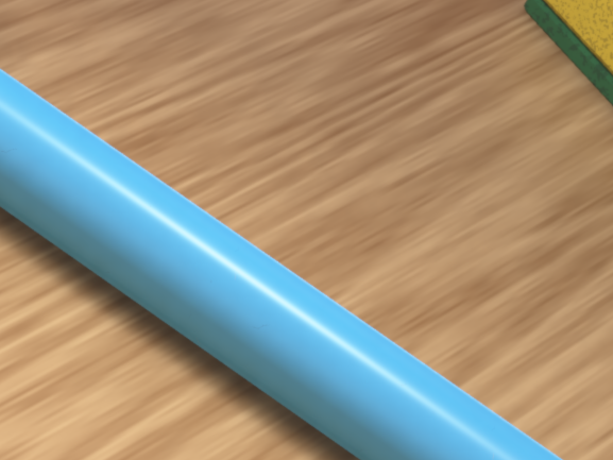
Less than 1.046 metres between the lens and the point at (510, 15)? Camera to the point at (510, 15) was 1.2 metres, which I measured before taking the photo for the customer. No
